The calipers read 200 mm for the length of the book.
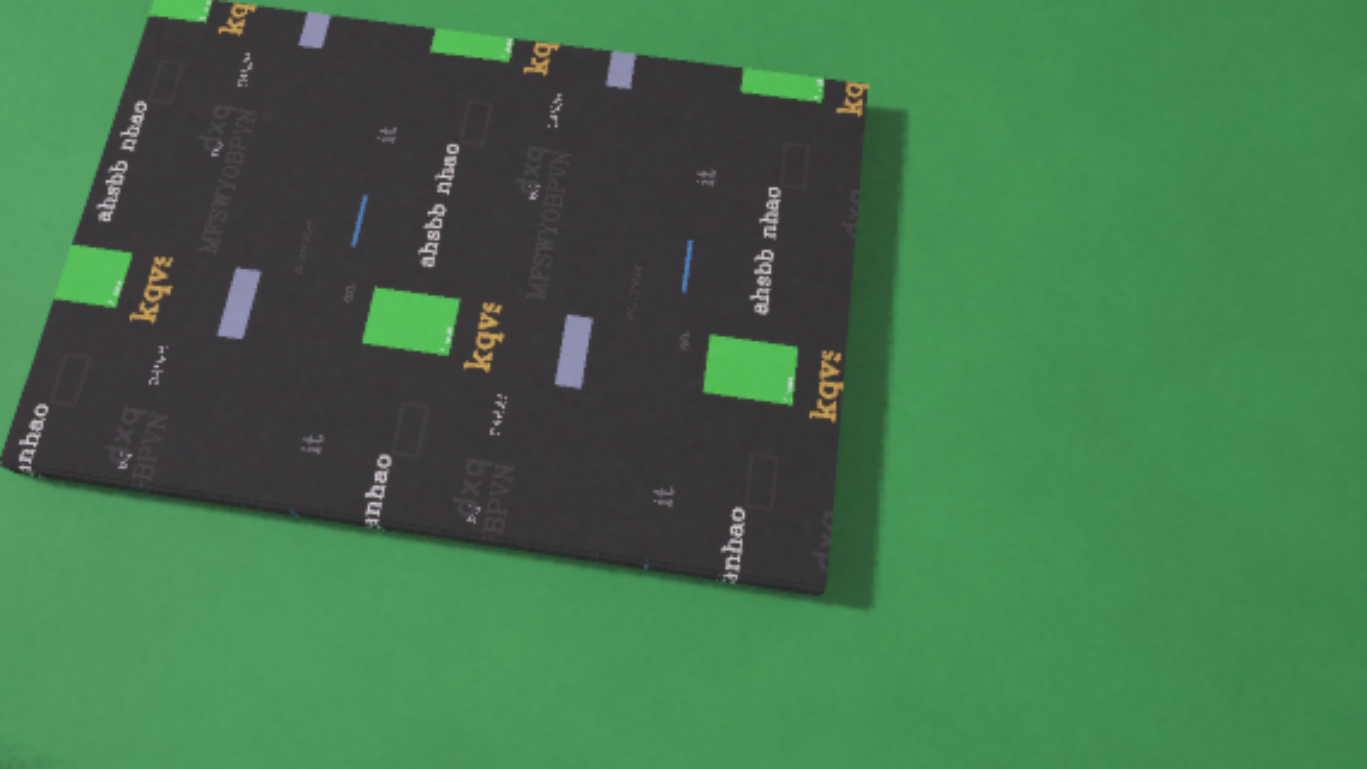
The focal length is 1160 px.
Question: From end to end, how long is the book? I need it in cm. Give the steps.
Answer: Real size ≈ 20.0 cm (from the question)
There's nothing to calculate: the length is 20.0 cm.
